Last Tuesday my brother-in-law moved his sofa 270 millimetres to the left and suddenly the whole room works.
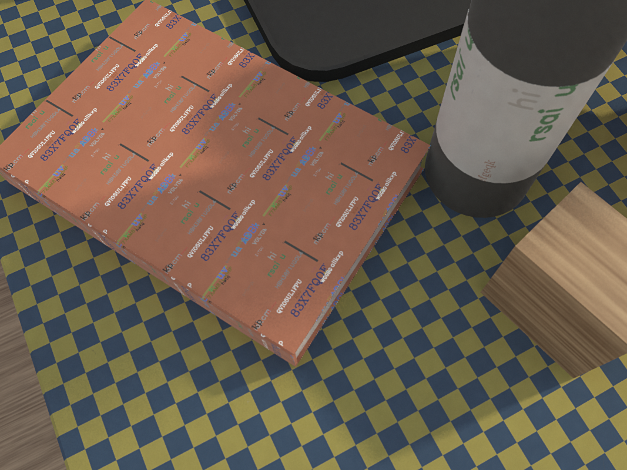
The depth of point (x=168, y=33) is 348 millimetres.
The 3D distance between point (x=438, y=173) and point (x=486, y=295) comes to 69 millimetres.
